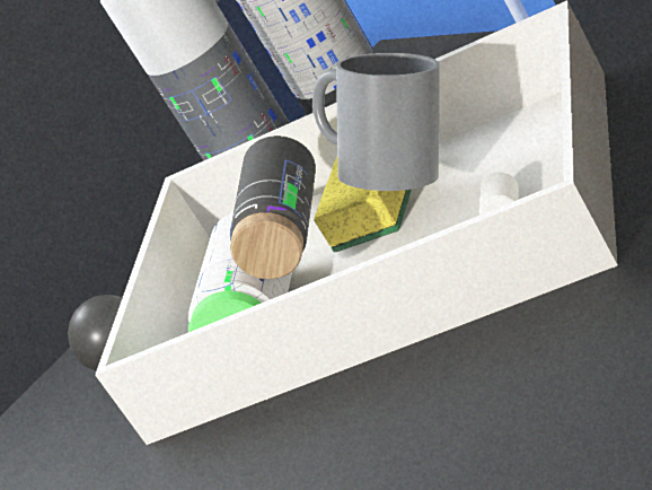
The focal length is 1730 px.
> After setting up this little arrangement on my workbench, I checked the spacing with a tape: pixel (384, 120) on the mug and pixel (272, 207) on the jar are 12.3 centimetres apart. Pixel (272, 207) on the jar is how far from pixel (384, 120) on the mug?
12.3 centimetres
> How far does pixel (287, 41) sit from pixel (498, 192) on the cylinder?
39.5 centimetres
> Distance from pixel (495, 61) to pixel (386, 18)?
291.6 centimetres
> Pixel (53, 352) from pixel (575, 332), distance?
98.6 centimetres
